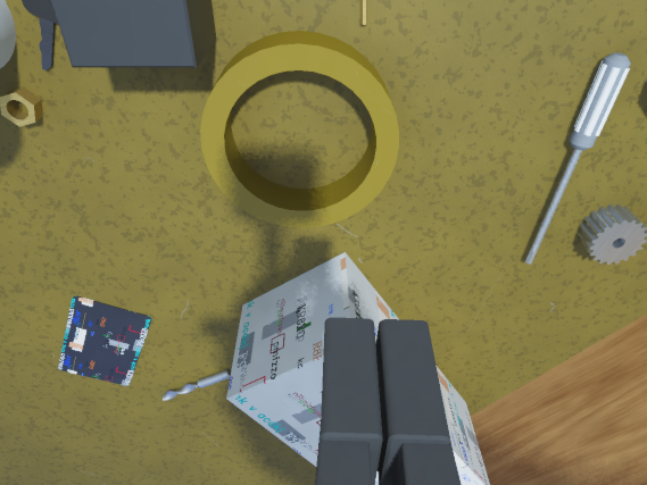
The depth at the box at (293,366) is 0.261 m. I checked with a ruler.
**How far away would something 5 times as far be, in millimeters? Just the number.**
1305

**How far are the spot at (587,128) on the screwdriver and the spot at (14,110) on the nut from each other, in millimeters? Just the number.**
297

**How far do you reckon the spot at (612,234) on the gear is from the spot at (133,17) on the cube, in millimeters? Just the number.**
277

